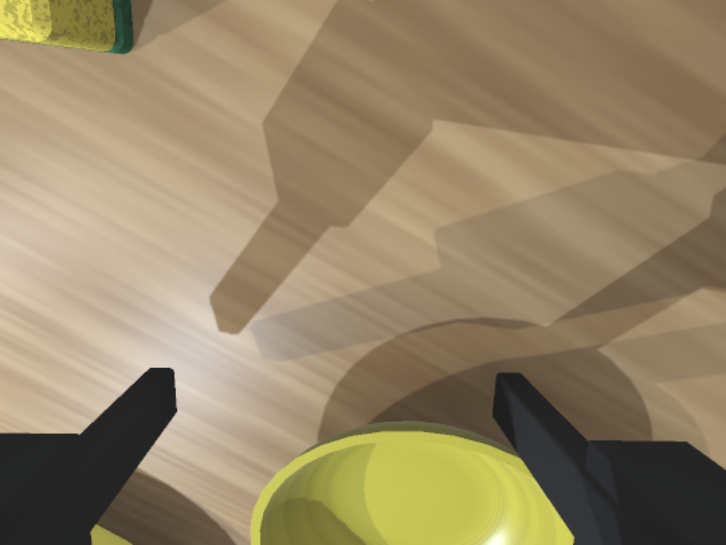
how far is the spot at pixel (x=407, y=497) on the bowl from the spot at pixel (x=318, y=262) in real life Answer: 3 inches
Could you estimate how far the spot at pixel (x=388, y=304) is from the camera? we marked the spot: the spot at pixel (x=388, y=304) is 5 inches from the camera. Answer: 5 inches
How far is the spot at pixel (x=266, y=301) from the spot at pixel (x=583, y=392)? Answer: 4 inches
